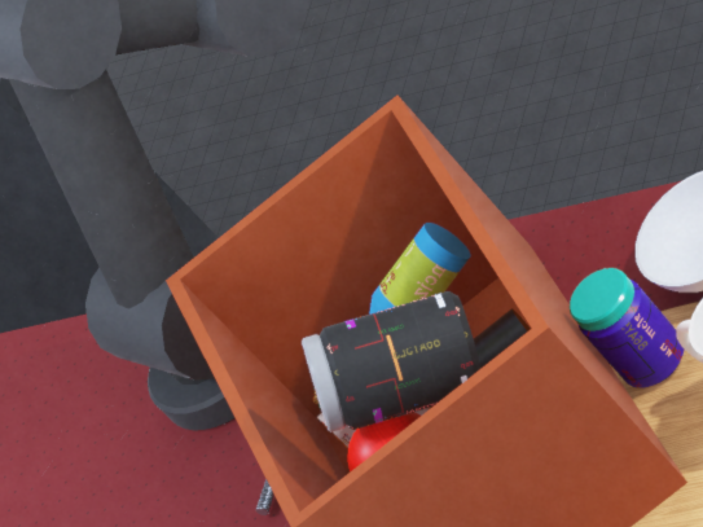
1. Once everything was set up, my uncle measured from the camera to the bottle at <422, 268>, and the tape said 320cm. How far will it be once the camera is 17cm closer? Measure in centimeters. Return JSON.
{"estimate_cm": 303}
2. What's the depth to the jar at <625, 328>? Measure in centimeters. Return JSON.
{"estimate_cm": 315}
